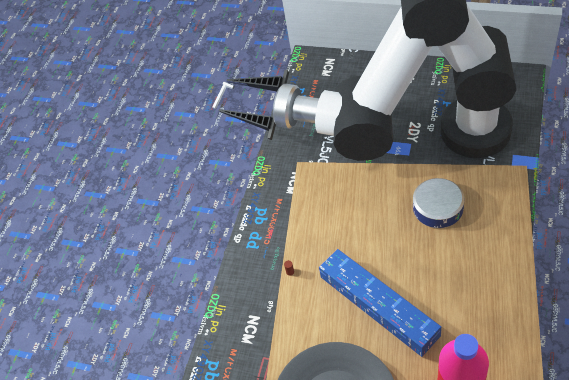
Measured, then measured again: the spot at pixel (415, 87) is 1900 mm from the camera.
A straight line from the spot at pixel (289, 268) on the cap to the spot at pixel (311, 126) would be 424 mm long.
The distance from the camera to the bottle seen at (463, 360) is 1258 mm.
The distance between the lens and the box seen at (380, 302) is 1511 mm.
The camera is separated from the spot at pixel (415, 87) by 1900 mm.
